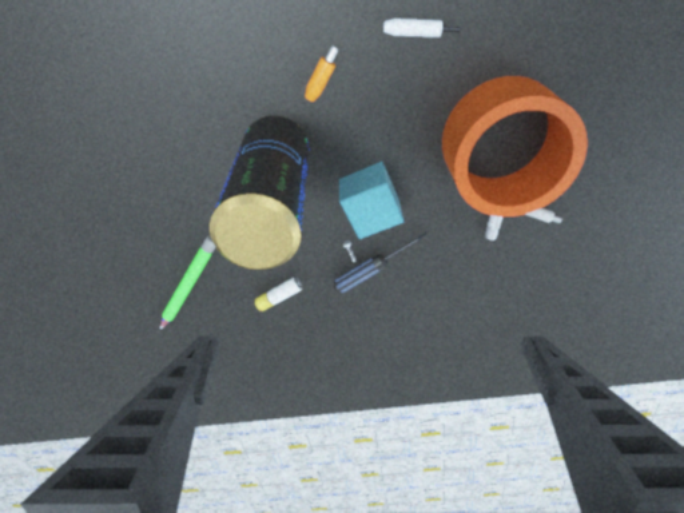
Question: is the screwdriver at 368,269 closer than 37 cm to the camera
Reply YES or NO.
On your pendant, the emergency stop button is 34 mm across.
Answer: NO

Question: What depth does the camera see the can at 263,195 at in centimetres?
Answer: 25.7

